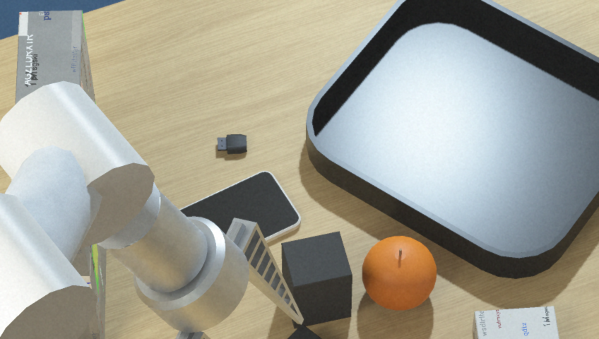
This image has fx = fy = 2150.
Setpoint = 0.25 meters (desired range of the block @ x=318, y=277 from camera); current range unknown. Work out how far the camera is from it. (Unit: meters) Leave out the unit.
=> 1.91
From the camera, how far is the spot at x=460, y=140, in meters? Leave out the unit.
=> 2.08
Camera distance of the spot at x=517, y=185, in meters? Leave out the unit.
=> 2.05
